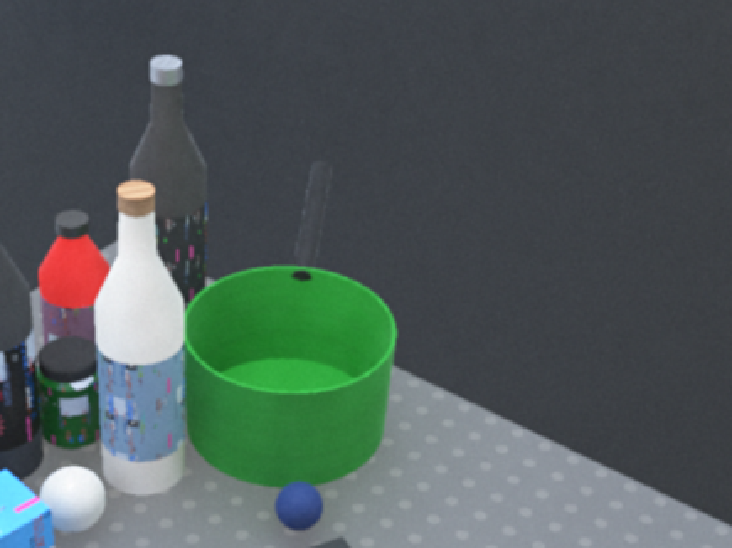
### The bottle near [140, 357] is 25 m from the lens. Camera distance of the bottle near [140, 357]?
I think there's been a mix-up: it looks like 1.21 m, not 25 m.

